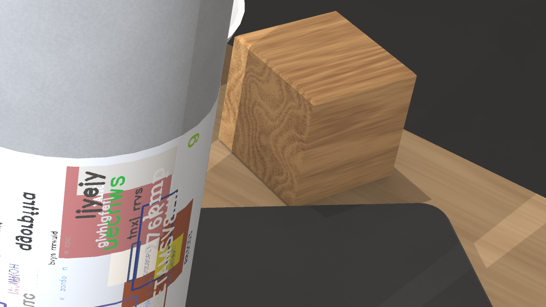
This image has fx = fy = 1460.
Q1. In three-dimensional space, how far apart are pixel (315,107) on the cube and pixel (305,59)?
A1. 0.033 metres or so.

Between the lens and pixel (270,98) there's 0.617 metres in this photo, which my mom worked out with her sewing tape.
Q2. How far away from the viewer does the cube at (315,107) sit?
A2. That's 0.594 metres.

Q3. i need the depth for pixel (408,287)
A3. The camera is 0.583 metres from pixel (408,287).

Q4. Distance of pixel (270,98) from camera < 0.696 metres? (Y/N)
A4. Y

